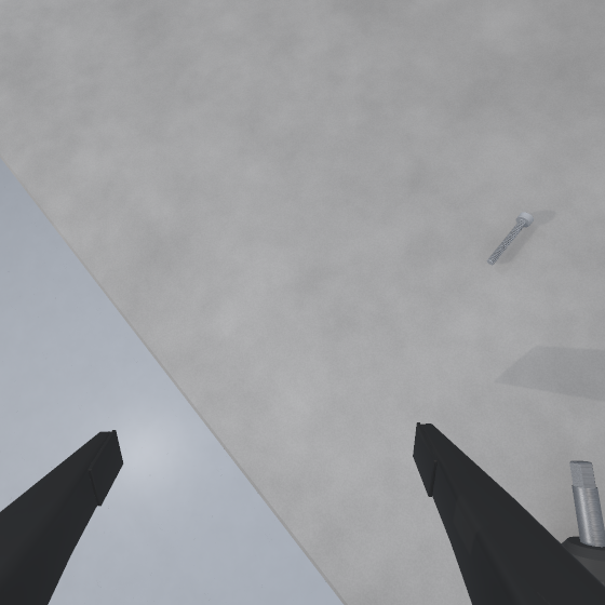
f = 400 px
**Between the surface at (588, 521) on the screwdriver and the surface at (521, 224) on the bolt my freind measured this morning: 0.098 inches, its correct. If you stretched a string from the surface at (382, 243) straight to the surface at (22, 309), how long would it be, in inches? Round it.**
approximately 54 inches

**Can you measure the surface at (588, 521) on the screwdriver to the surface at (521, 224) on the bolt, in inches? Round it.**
It looks closer to 6 inches, so I'd double-check that 0.098 inches.

